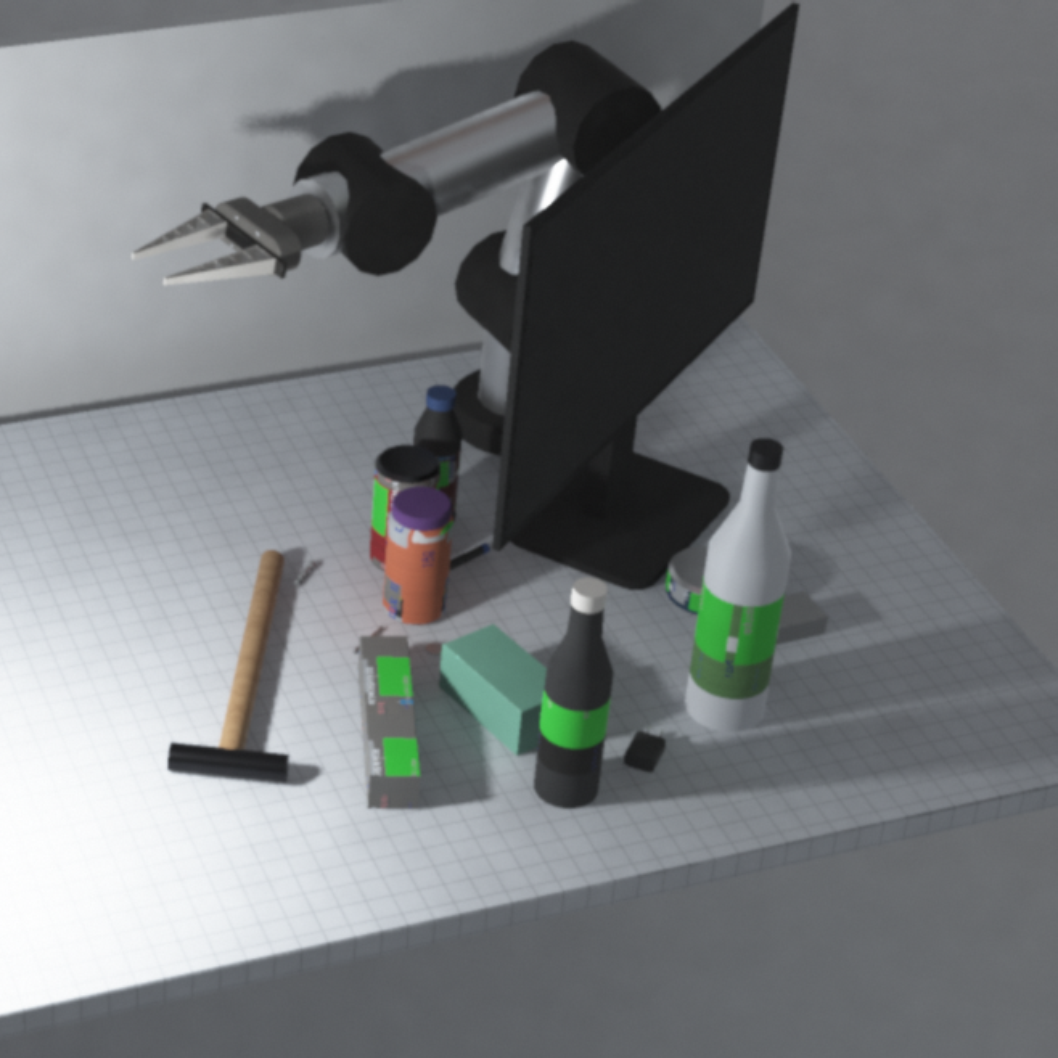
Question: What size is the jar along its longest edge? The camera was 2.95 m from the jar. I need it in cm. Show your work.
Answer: Distance from the camera = 295.0 cm (given)
Edge pixels: (413, 624), (422, 488)
Apparent span = sqrt((422 - 413)^2 + (624 - 488)^2) = 136 px
Focal length ≈ 2760 px
Actual span = distance from the camera * apparent span / focal length = 295.0 * 136 / 2760 = 14.5 cm
